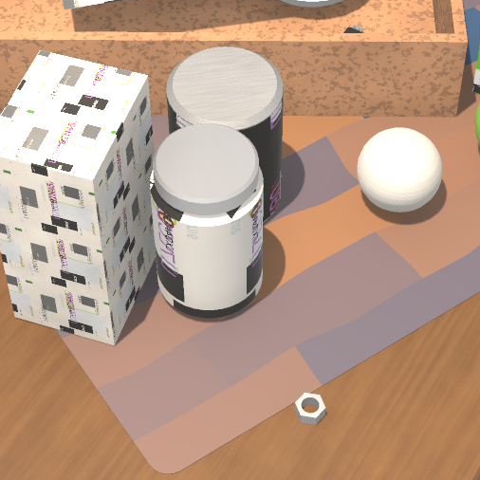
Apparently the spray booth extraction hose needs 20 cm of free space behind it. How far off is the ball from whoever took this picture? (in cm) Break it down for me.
Real size ≈ 5.4 cm
Opposite edges: (359, 180), (440, 159)
Size in the image = √((440 - 359)² + (180 - 159)²) = 84 px
Focal length ≈ 1390 px
Depth = focal length × real size / size in the image = 1390 × 5.4 / 84 = 89.4 cm
